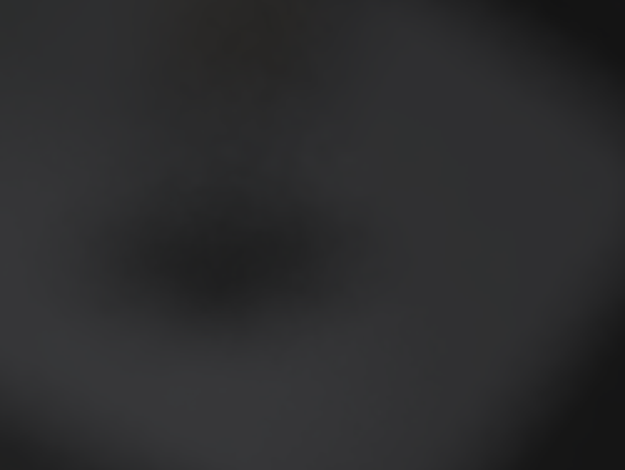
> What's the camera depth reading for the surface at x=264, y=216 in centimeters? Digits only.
19.5
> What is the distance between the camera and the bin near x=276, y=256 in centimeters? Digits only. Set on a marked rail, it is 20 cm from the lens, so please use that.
20
